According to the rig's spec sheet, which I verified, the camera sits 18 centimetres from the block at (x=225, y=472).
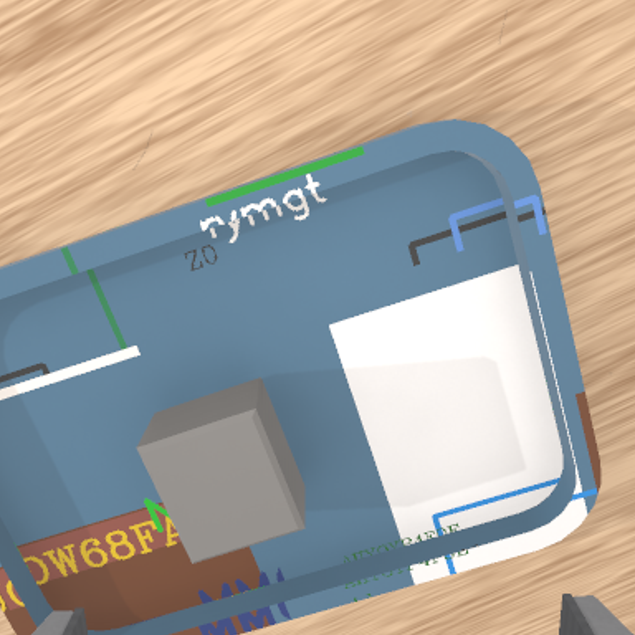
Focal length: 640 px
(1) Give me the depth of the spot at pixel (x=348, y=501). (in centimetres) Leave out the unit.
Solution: 21
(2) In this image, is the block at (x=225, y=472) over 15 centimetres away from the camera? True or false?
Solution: True.
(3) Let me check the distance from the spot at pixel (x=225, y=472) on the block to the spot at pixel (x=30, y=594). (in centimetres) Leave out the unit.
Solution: 9
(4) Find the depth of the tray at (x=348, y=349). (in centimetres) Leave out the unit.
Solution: 20
